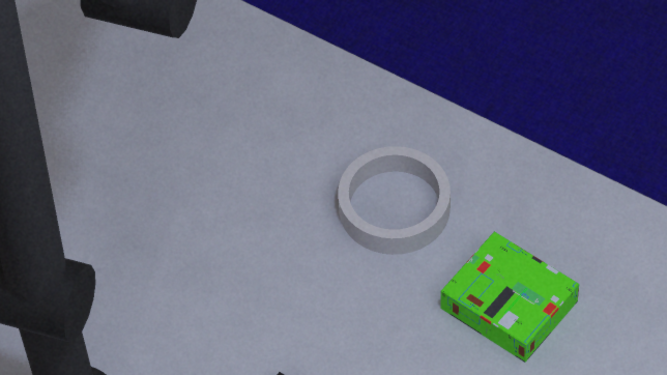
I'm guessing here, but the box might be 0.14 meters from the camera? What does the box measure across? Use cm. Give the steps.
Depth ≈ 181.8 cm
Endpoints: (463, 266), (556, 326)
Apparent size = √((556 − 463)² + (326 − 266)²) = 111 px
Focal length ≈ 2240 px
Real size = depth × apparent size / focal length = 181.8 × 111 / 2240 = 9.0 cm
